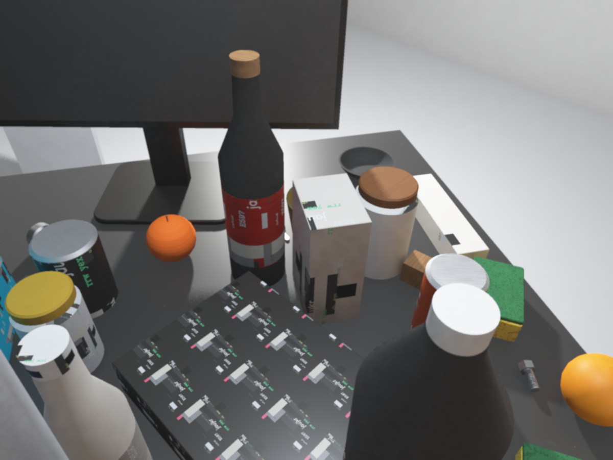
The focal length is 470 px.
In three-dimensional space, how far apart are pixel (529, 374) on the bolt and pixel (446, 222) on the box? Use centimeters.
24.1 cm
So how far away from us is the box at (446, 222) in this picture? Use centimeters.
69.1 cm
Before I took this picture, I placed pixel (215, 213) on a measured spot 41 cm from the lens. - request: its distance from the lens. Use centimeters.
41 cm
